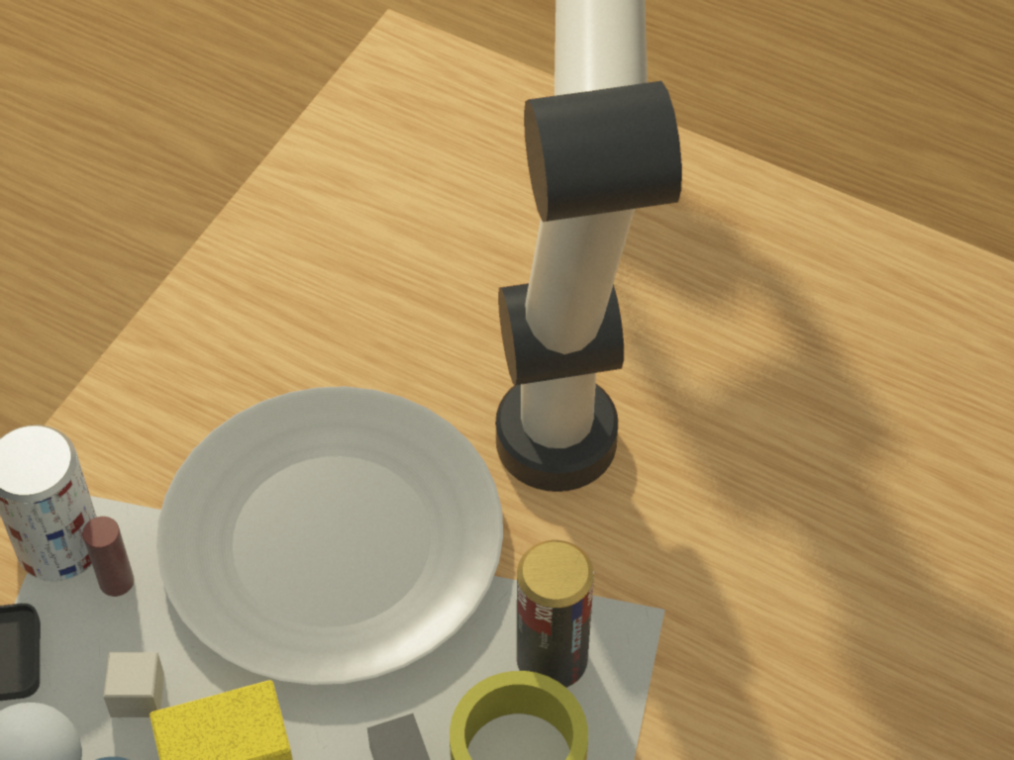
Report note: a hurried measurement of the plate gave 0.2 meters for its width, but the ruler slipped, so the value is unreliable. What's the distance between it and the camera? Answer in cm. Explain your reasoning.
Actual size ≈ 26.1 cm
Endpoints: (157, 535), (502, 535)
Size in pixels = 502 - 157 = 345 px
Focal length ≈ 2040 px
Distance from the camera = focal length * actual size / size in pixels = 2040 * 26.1 / 345 = 154.3 cm
